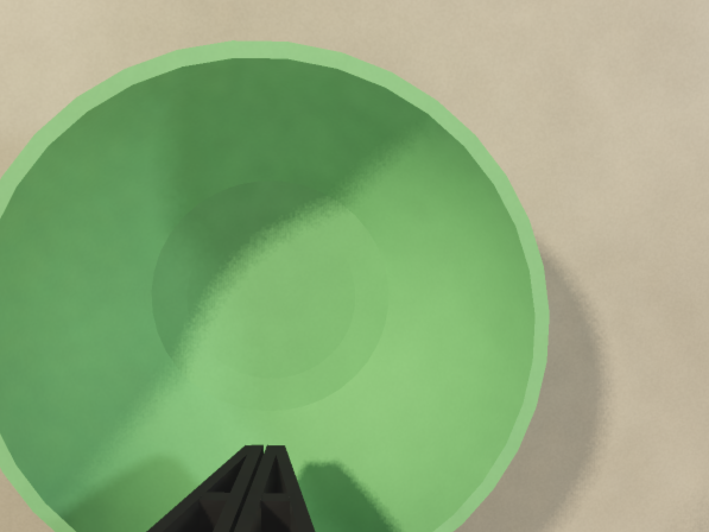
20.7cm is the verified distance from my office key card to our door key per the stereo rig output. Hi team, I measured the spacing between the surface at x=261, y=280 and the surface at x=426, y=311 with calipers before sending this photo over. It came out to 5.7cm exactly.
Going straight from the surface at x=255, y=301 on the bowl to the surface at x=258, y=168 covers 4.6cm.
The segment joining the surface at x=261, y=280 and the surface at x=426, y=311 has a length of 5.7cm.
